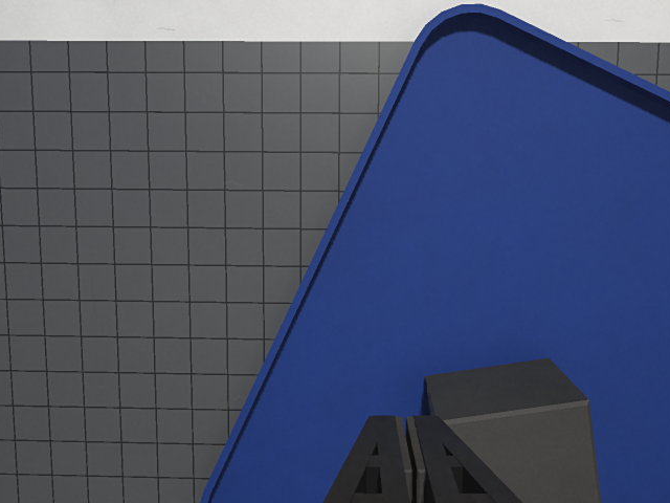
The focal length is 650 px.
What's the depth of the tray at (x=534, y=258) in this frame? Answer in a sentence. The tray at (x=534, y=258) sits about 28.4 cm away.
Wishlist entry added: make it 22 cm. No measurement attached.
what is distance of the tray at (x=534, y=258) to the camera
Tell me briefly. Looks like 28.4 cm.
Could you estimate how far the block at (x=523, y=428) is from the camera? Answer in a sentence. It's 23.6 cm away.
